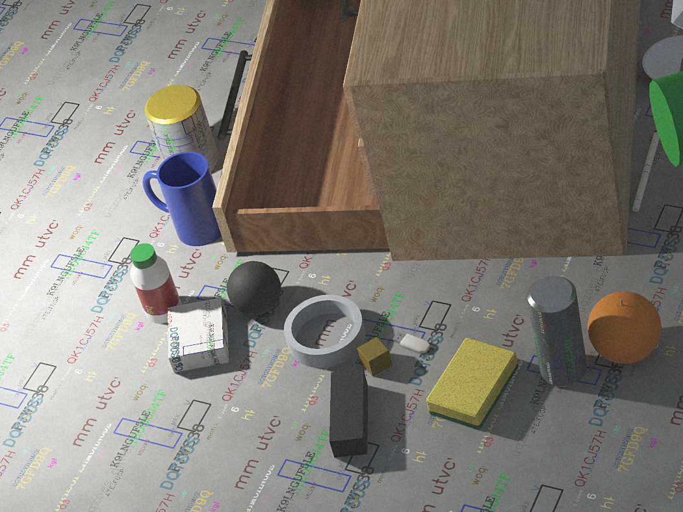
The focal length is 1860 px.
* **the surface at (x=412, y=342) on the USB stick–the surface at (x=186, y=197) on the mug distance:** 0.35 meters
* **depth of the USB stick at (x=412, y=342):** 2.17 meters
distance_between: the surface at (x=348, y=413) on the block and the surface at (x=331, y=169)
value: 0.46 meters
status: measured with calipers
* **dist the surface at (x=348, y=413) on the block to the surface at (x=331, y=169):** 0.46 meters
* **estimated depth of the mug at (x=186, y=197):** 2.51 meters
